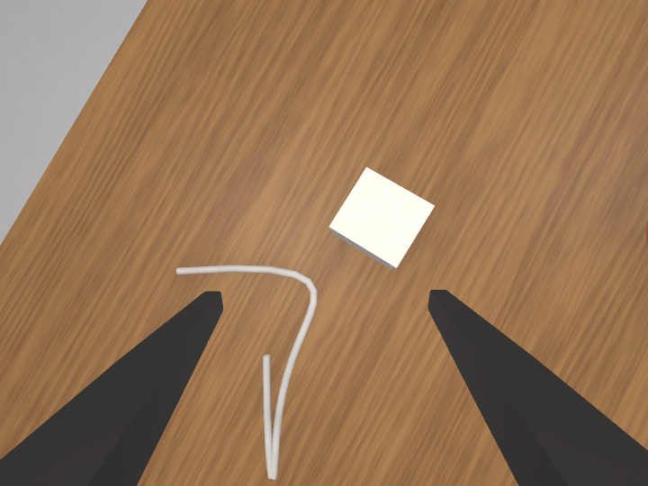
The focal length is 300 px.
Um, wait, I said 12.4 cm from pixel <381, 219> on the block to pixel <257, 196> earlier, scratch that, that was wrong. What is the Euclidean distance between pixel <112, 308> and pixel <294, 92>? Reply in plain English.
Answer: Between pixel <112, 308> and pixel <294, 92>, the distance is 23.1 cm.
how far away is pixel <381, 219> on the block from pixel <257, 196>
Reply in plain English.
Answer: The direct distance between pixel <381, 219> on the block and pixel <257, 196> works out to 10.4 cm.
